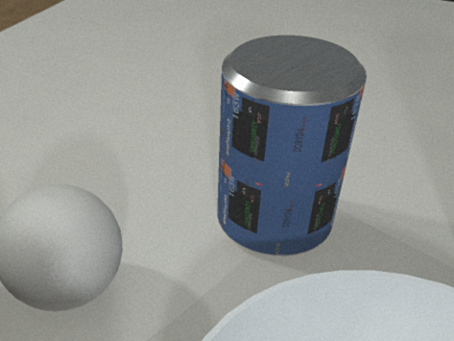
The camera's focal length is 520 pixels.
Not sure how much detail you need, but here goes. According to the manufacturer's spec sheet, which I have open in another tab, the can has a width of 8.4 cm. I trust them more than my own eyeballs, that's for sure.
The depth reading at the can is 30.5 cm.
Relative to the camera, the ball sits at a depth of 29 cm.
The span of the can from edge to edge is 8.4 cm.
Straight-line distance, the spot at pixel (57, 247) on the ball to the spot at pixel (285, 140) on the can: 14.5 cm.
